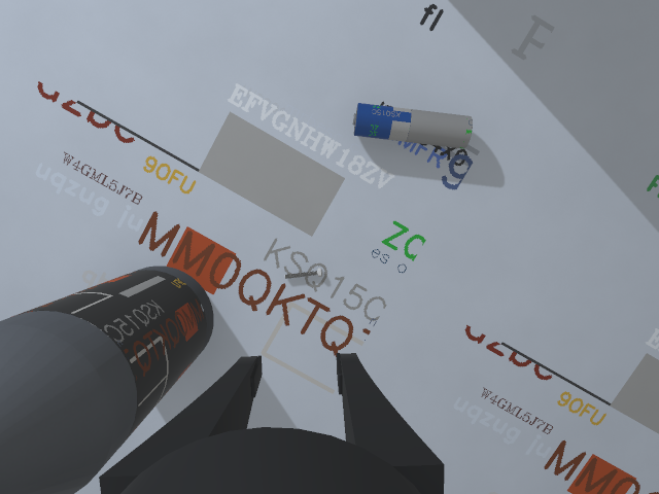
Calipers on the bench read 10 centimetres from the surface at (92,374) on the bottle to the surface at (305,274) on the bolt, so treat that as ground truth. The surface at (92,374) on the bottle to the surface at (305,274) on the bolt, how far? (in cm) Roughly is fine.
No need to estimate: it's 10 centimetres.
